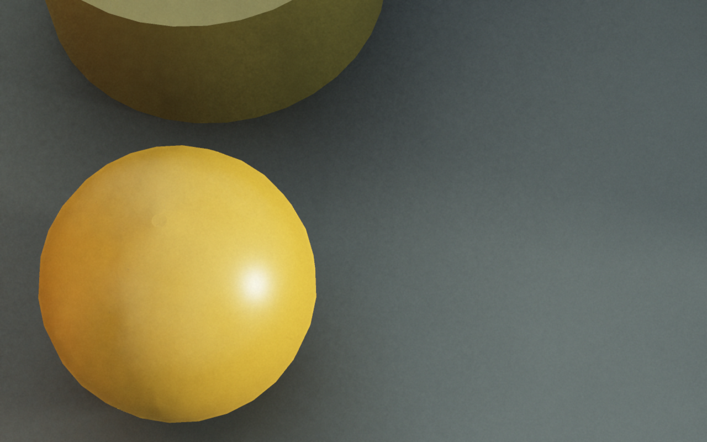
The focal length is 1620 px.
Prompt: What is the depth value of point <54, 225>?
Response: approximately 38 cm

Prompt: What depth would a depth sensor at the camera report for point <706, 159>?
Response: approximately 44.1 cm

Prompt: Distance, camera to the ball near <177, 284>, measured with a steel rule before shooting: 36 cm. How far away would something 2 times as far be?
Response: 72 cm

